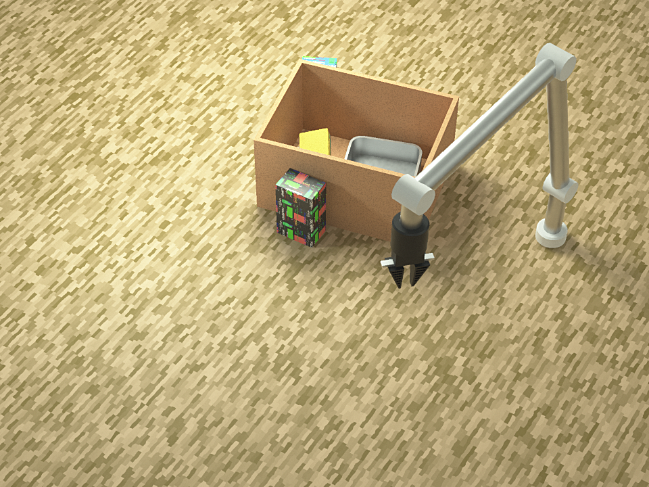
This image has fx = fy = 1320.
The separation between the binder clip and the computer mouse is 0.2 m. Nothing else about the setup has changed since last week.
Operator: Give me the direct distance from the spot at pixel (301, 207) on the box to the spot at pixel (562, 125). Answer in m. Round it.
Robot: 0.6 m
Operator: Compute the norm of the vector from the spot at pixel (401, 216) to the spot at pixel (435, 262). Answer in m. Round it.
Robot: 0.6 m
